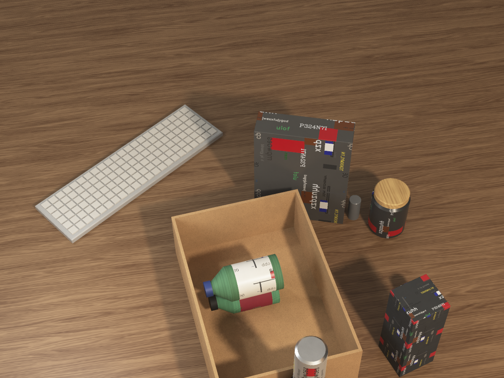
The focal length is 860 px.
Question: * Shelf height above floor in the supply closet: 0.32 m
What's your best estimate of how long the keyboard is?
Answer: It's 0.43 m long.

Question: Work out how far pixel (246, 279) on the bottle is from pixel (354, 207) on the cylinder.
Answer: Around 0.33 m.

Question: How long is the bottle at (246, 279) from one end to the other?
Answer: 0.15 m or so.

